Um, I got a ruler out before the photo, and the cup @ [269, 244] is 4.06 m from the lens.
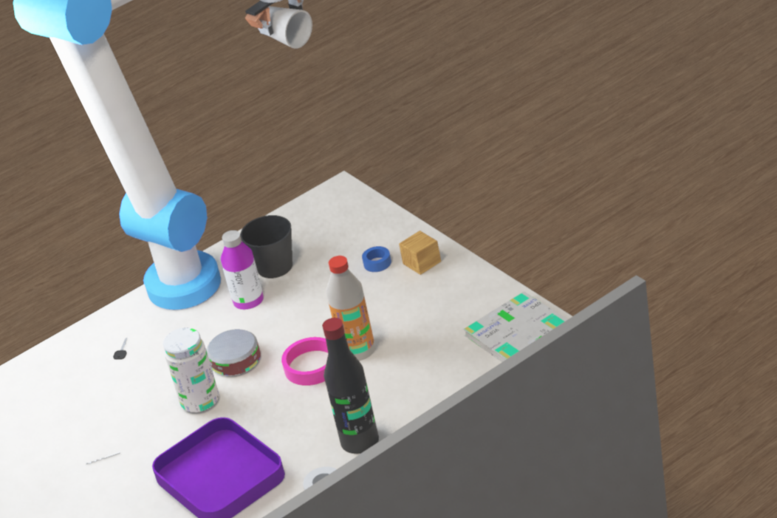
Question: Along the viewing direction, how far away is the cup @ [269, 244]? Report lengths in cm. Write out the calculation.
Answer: Distance ≈ 406.0 cm, as given
So the depth is 406.0 cm.
